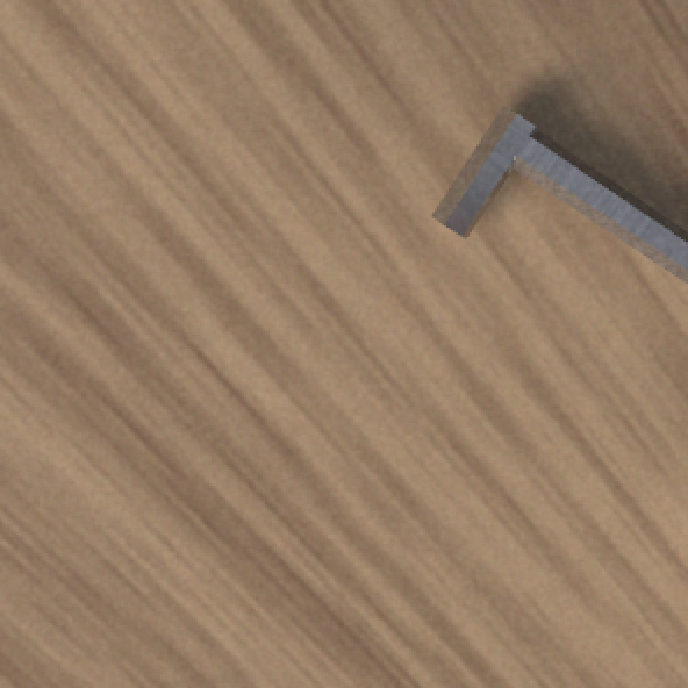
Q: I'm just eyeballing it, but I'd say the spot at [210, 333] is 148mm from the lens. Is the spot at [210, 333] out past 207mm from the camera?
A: no
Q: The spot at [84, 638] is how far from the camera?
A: 166mm
